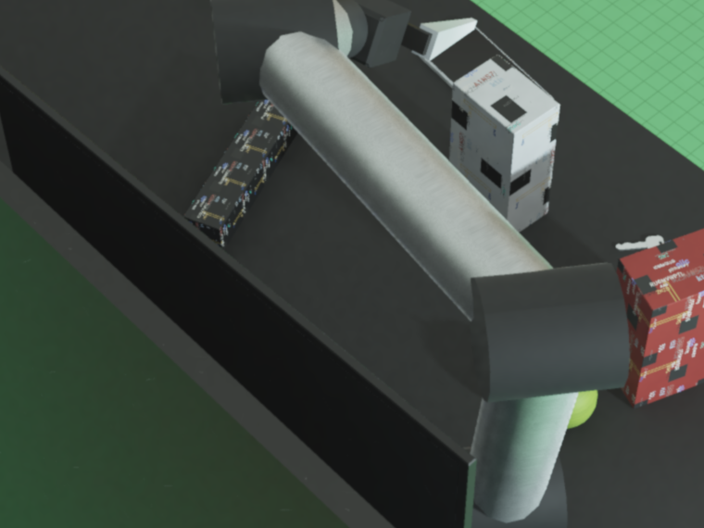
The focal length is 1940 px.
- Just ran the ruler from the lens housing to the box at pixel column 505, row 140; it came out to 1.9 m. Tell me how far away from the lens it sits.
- 1.9 m from the camera.
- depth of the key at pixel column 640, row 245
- The camera is 2 m from the key at pixel column 640, row 245.
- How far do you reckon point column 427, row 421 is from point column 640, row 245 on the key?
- It comes to 0.74 m.
